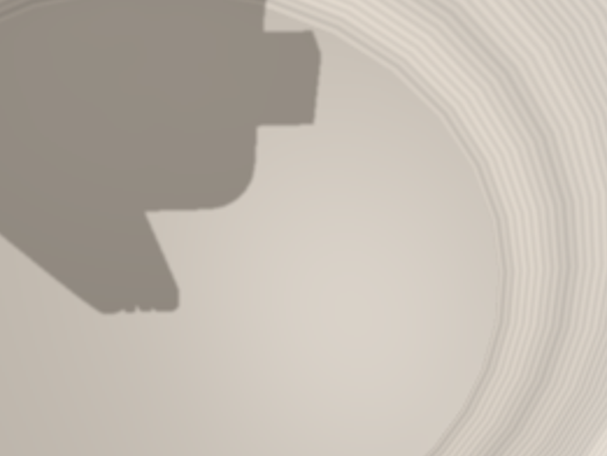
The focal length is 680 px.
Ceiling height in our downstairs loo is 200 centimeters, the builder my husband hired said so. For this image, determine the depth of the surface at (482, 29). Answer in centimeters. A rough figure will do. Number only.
12
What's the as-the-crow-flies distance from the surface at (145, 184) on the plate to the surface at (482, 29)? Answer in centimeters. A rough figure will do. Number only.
6
